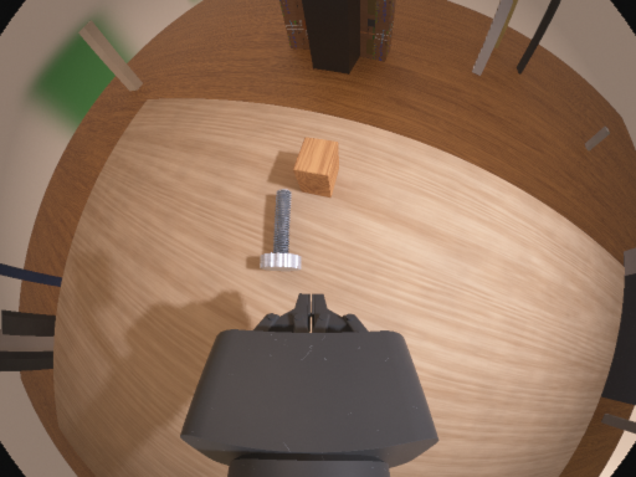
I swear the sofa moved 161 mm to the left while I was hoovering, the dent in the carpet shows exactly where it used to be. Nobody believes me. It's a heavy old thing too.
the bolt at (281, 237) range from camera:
268 mm
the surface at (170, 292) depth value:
300 mm
